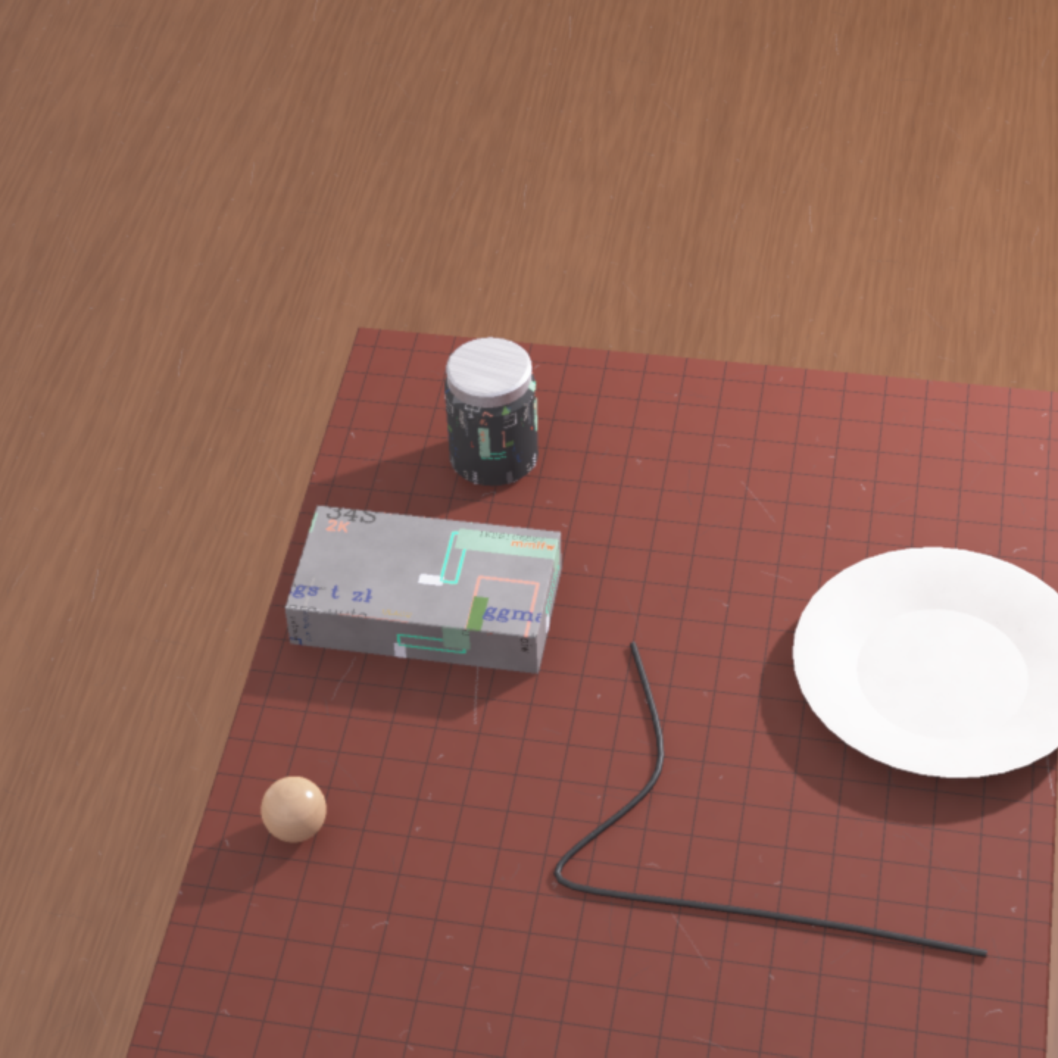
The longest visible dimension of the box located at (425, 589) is 0.18 meters.
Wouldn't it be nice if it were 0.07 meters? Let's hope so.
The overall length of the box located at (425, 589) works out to 0.18 meters.
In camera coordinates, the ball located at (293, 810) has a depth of 1.68 meters.
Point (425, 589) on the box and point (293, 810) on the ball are 0.2 meters apart.
